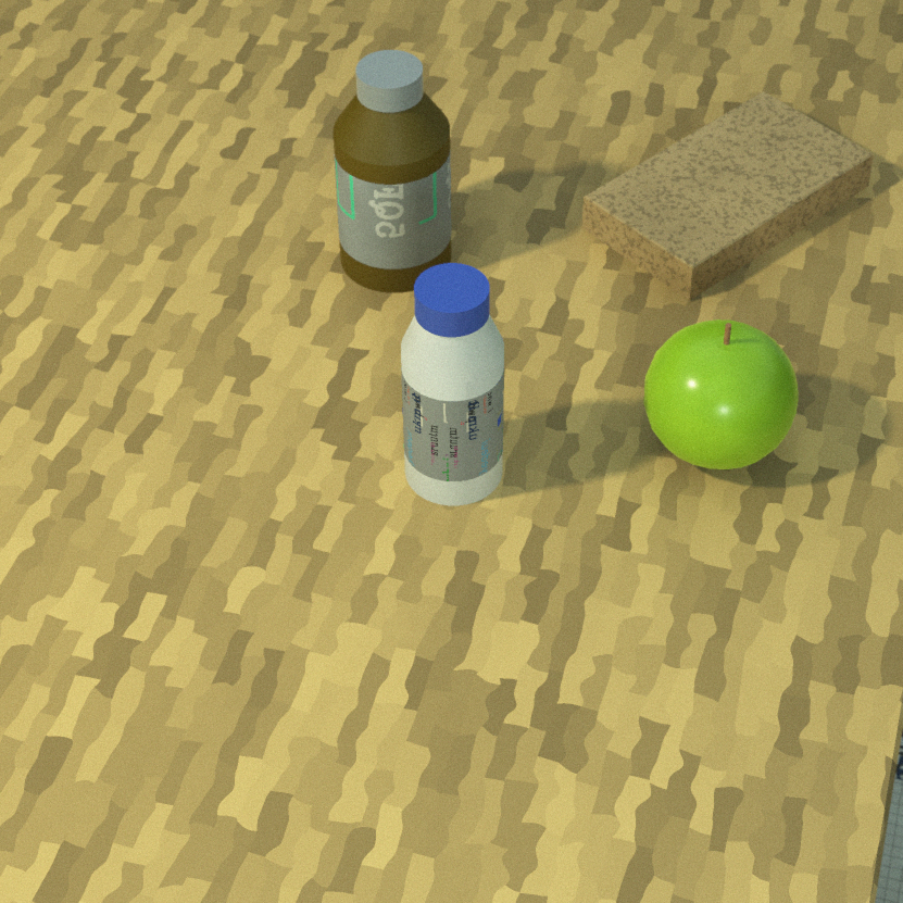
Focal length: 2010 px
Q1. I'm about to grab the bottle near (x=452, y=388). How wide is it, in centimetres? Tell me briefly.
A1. Something like 4.1 centimeters.

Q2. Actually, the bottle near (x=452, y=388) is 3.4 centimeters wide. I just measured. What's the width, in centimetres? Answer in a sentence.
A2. The stated value is 3.4 centimeters.

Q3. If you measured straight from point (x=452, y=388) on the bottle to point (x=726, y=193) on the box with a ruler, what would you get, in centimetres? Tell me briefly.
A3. 19 centimeters

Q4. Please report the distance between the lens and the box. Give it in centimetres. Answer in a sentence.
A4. That's 79.9 centimeters.

